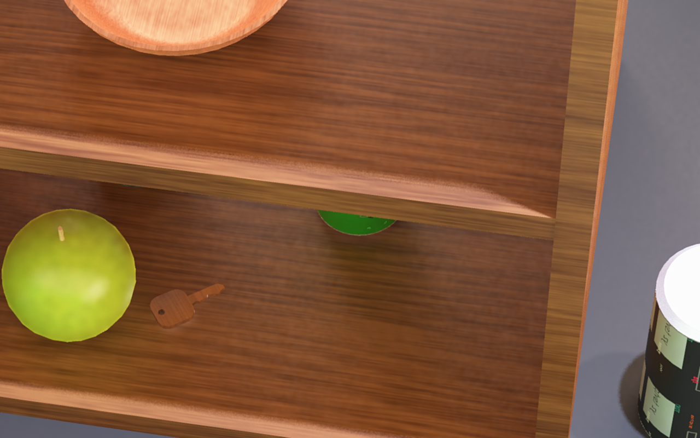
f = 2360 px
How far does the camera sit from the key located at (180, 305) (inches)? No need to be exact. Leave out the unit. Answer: 54
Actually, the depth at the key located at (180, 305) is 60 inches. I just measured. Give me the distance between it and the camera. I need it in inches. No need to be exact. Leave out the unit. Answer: 60
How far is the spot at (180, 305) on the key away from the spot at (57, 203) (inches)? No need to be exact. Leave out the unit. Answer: 5
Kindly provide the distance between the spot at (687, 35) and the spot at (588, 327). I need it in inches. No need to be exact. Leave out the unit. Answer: 10
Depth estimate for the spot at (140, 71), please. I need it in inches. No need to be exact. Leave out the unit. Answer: 51
